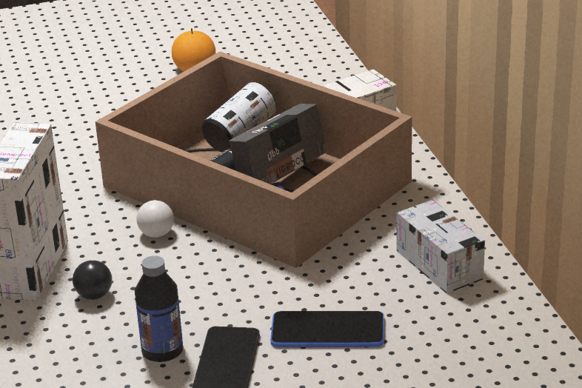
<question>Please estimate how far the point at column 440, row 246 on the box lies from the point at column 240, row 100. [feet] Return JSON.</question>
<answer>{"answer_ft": 1.6}</answer>
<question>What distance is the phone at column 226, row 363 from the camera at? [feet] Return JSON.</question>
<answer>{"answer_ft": 6.6}</answer>
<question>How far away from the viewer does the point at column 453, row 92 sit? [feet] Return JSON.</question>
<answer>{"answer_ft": 8.7}</answer>
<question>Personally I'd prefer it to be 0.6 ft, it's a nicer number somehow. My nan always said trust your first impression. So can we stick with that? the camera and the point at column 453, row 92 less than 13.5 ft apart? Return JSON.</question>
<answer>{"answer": true}</answer>
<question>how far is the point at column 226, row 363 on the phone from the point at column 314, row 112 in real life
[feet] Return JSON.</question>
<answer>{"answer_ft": 1.8}</answer>
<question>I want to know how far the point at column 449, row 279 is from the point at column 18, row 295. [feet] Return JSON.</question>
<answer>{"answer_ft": 2}</answer>
